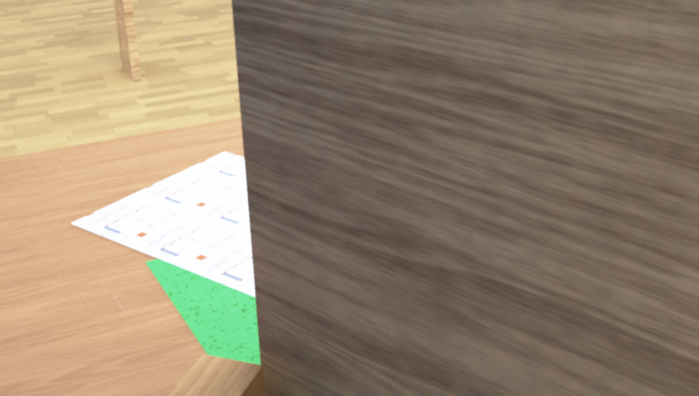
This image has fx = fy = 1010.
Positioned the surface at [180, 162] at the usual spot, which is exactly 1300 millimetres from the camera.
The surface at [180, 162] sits 1300 millimetres from the camera.
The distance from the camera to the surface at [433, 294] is 651 millimetres.
